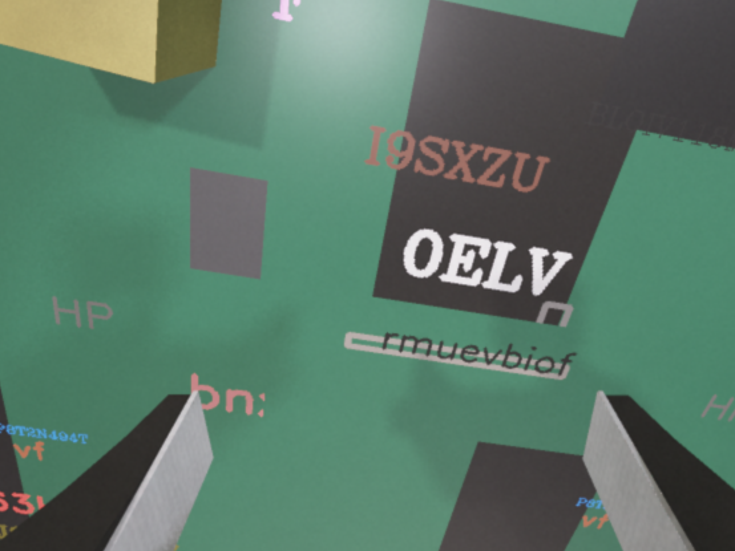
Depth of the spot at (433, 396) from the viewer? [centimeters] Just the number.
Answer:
29.3
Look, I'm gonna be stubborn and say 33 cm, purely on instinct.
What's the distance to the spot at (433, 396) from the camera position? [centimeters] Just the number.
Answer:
29.3
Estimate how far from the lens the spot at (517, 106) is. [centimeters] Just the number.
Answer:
21.5
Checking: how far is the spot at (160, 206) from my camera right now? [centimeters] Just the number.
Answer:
24.4
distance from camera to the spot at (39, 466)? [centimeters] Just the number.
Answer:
33.1
